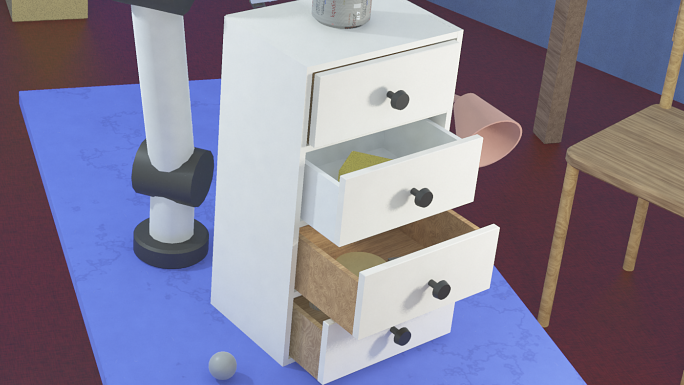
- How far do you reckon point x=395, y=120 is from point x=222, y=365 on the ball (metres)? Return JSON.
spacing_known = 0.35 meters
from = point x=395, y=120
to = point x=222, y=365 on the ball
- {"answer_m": 0.35}
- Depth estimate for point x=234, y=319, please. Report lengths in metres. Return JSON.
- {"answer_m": 1.69}
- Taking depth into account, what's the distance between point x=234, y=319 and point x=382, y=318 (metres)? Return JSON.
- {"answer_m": 0.25}
